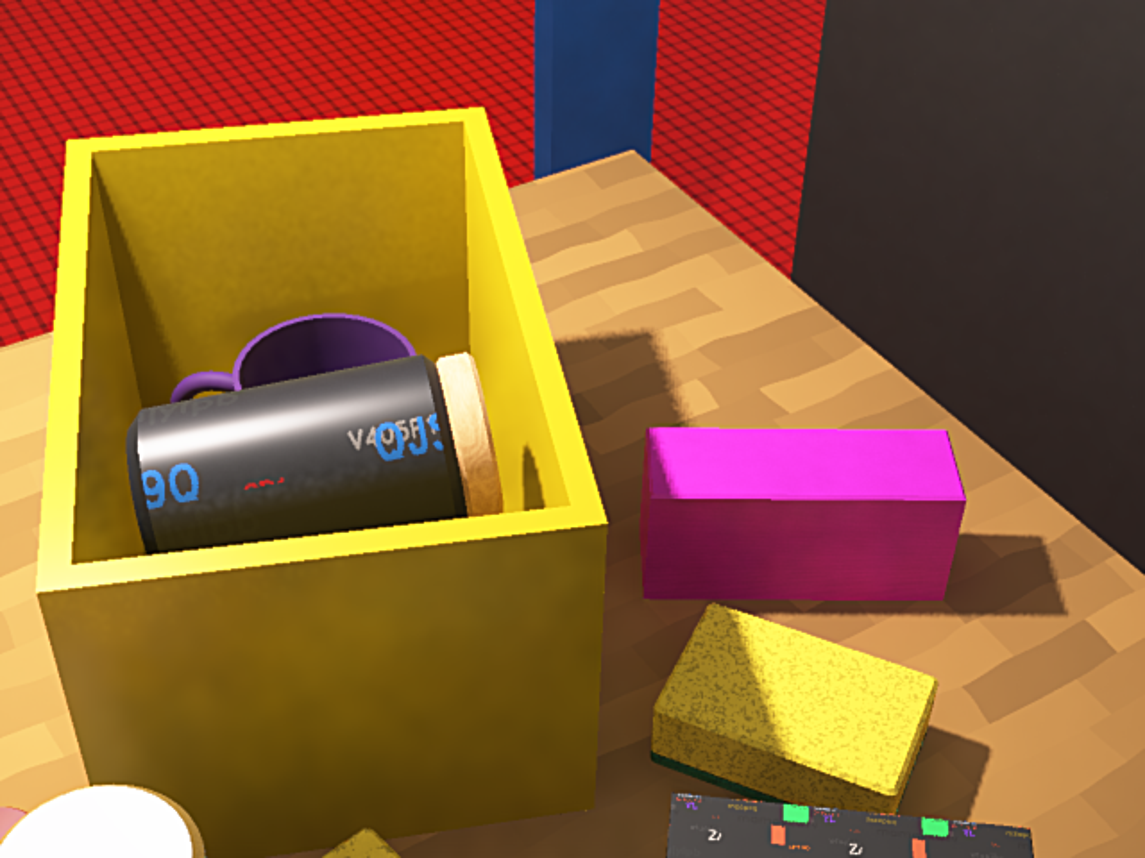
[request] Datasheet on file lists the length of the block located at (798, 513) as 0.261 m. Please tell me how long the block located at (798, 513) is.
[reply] 0.261 m
